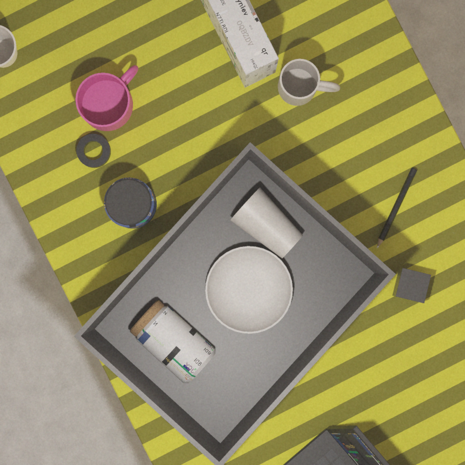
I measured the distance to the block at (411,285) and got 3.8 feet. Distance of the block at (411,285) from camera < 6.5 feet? yes
